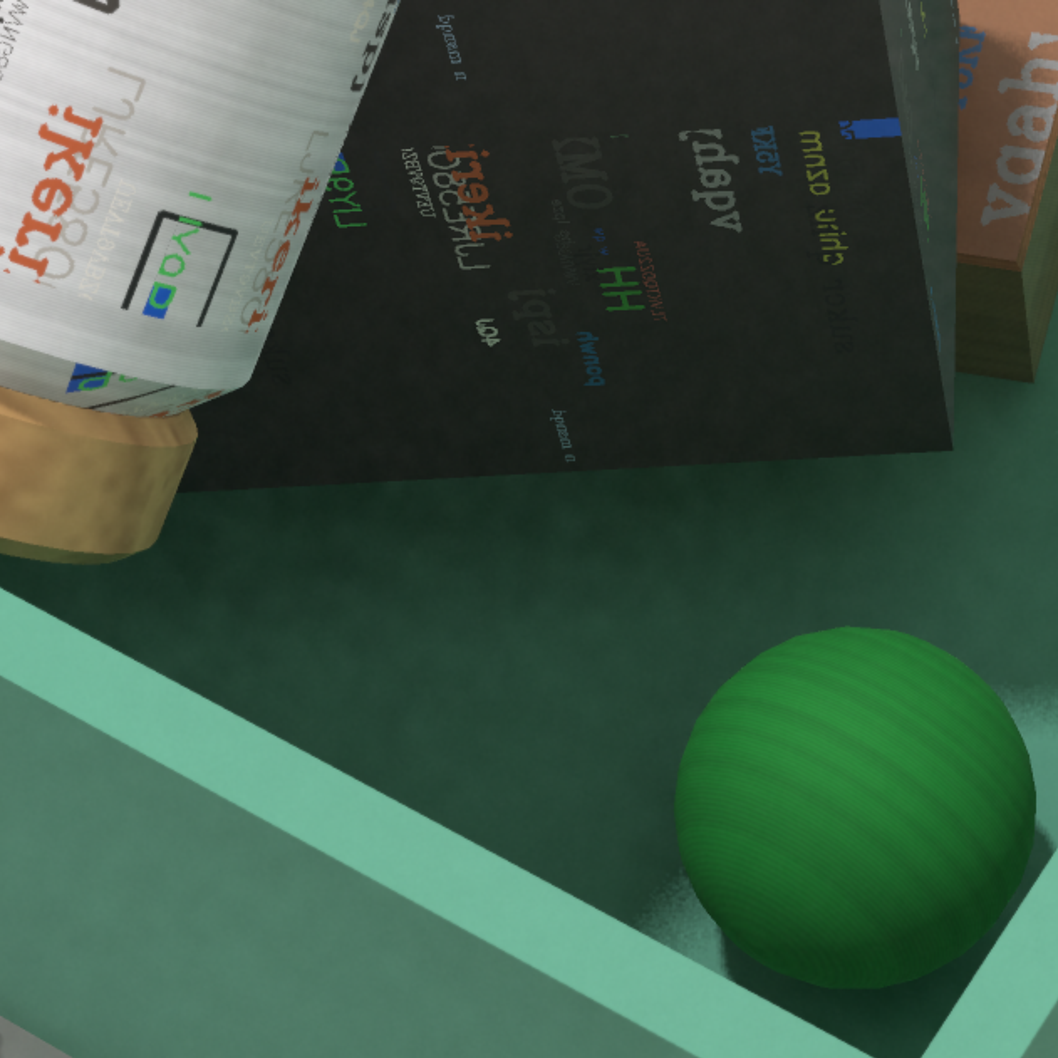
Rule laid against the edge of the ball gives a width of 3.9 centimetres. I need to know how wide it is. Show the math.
Actual size = 3.9 cm (given)
So the width is 3.9 cm.
